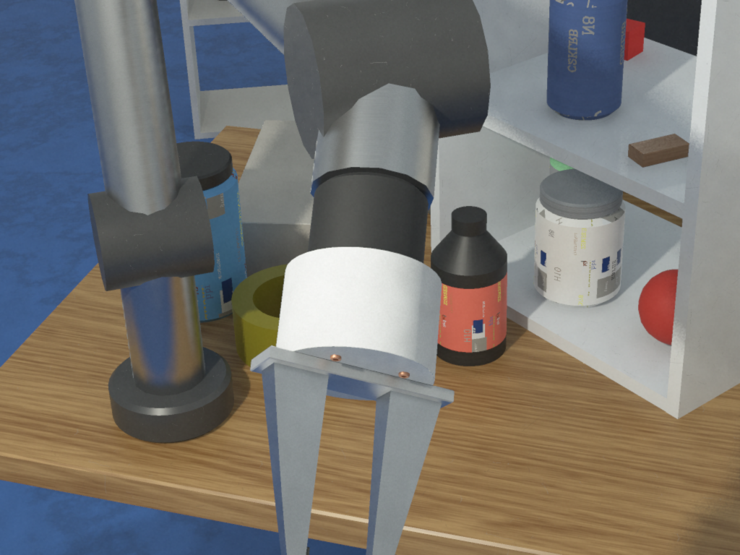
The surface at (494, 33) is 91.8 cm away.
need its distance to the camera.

91.8 cm

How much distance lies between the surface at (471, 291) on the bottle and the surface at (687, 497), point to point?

Approximately 17.9 cm

